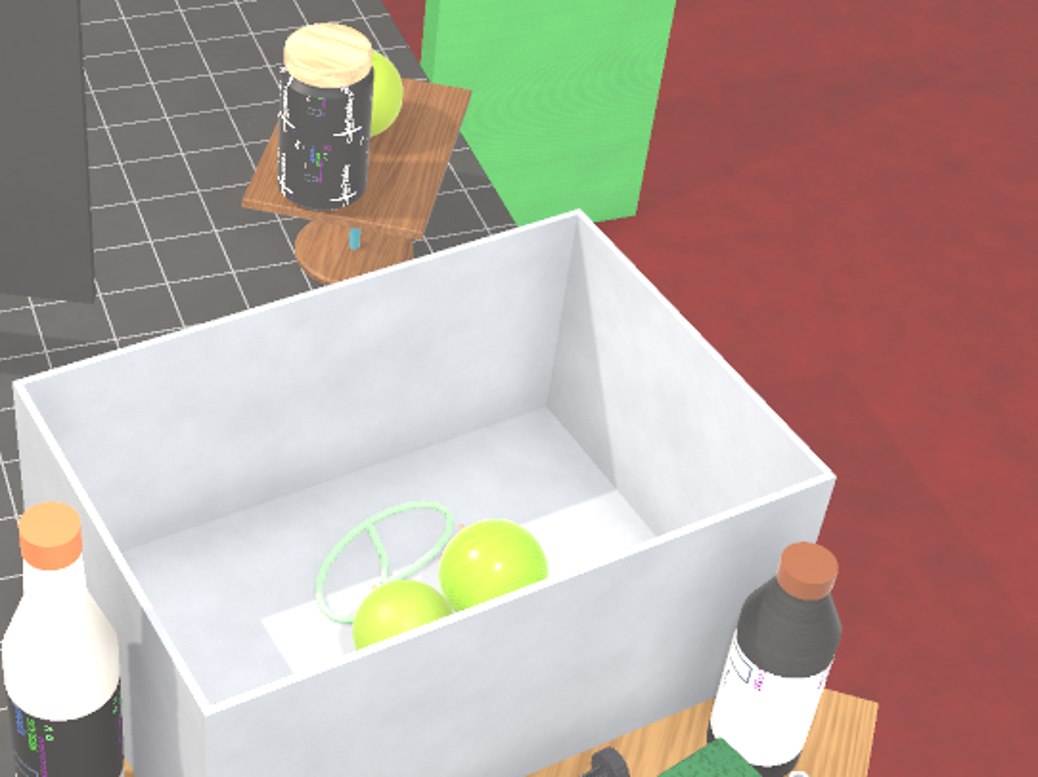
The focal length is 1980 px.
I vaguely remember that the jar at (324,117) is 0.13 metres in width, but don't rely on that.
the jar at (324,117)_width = 0.06 metres
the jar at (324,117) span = 0.12 metres
